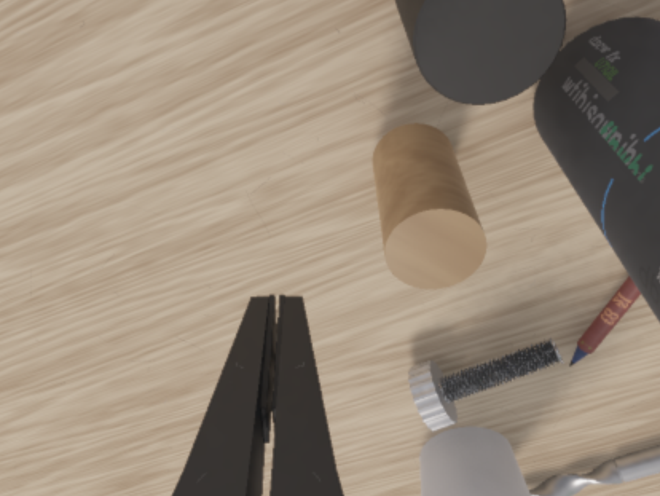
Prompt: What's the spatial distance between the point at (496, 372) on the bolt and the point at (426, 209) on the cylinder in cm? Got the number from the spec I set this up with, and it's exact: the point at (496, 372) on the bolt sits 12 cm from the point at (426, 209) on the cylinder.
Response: 12cm

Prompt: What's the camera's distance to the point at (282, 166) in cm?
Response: About 21.7cm

